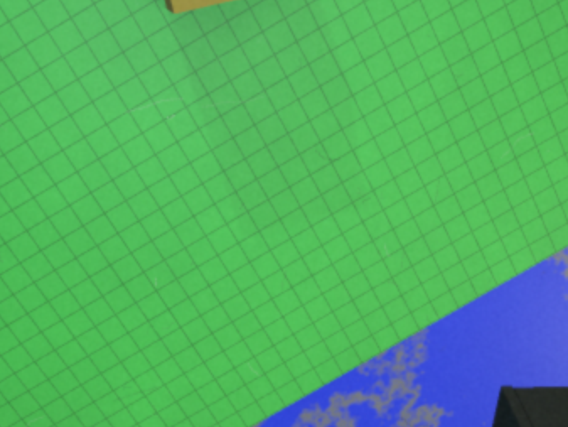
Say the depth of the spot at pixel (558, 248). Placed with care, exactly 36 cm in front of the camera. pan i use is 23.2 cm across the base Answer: 36 cm
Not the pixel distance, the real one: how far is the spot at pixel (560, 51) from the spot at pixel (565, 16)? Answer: 1.5 cm
